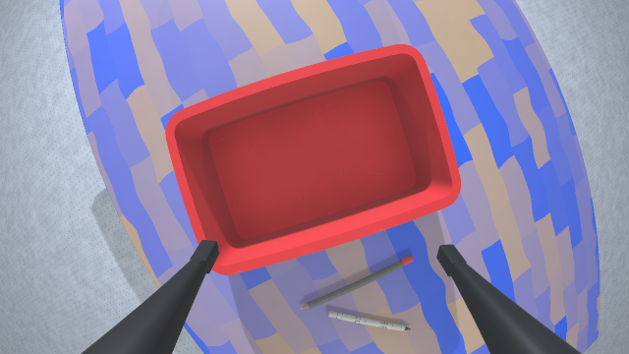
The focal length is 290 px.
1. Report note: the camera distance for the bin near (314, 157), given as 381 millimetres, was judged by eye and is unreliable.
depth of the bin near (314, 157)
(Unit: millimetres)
277 millimetres.
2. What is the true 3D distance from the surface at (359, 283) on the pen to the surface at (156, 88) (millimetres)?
303 millimetres.
